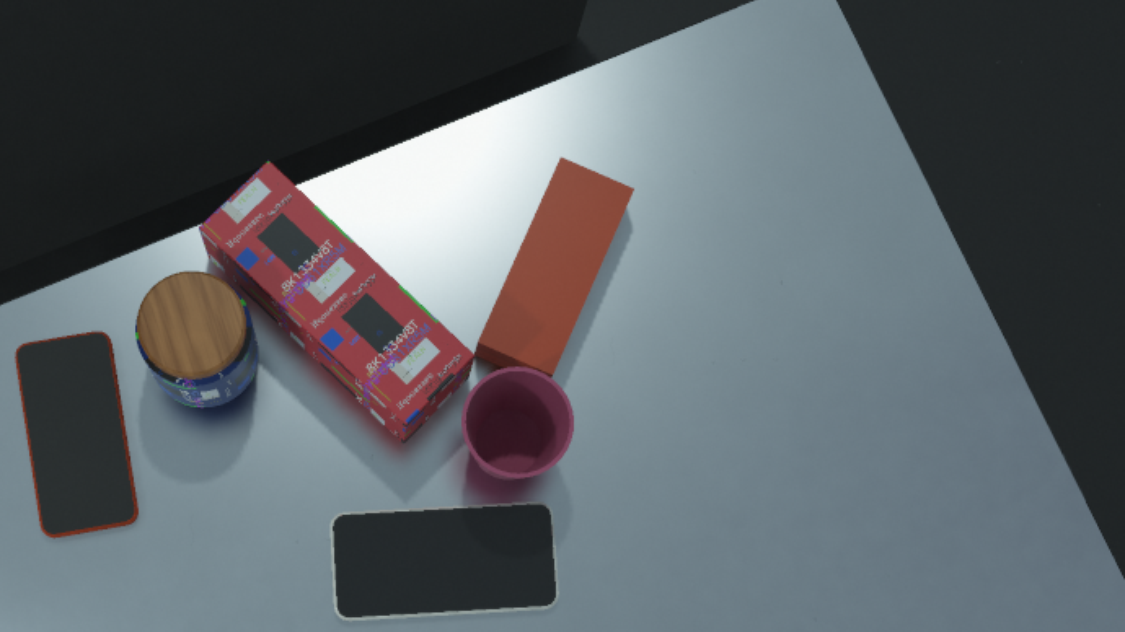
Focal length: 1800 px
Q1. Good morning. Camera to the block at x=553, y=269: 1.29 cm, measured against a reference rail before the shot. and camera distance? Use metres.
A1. That 1.29 cm doesn't fit this picture. I'd estimate 1.29 m.

